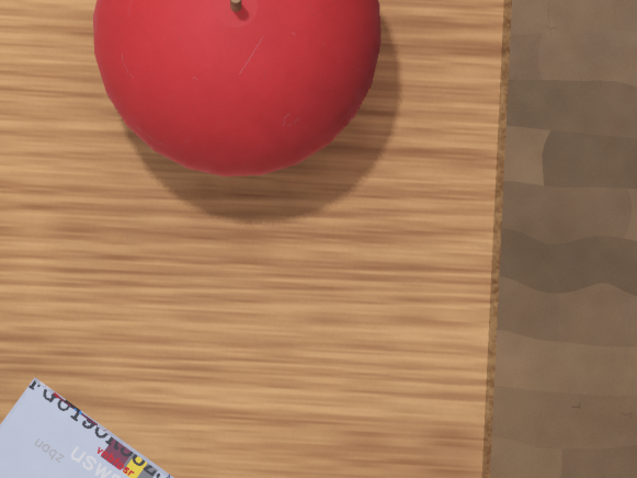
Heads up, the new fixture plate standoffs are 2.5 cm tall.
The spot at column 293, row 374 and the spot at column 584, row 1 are 89.9 cm apart.
